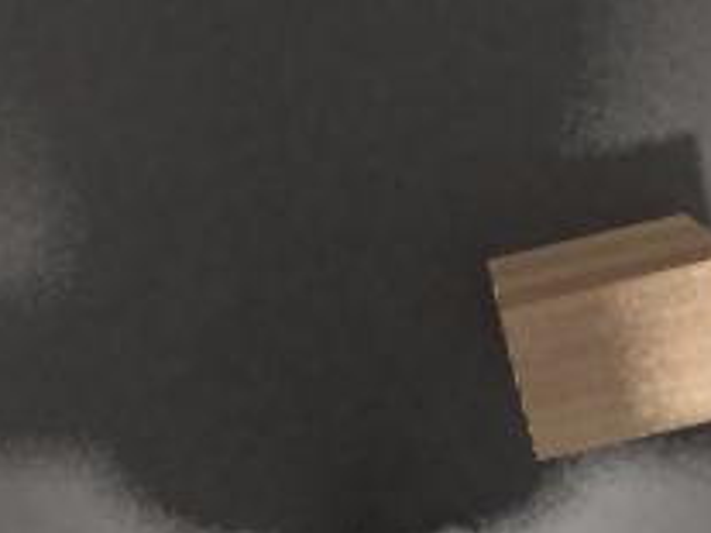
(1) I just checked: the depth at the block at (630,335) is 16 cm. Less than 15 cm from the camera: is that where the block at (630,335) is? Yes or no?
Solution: No
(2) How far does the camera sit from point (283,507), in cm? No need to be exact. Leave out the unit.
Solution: 20
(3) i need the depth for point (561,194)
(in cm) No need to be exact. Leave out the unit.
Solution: 19
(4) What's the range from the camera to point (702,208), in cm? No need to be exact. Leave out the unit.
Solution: 19
